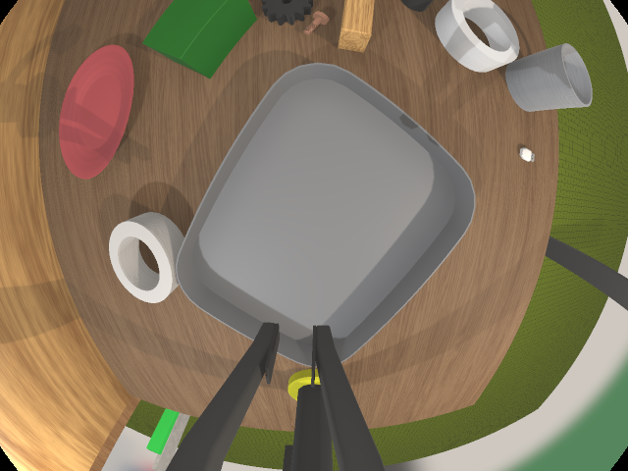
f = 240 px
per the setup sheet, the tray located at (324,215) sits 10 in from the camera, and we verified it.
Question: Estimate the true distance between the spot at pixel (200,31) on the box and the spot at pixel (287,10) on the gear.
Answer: 3.9 in

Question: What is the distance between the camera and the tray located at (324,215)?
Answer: 10 in

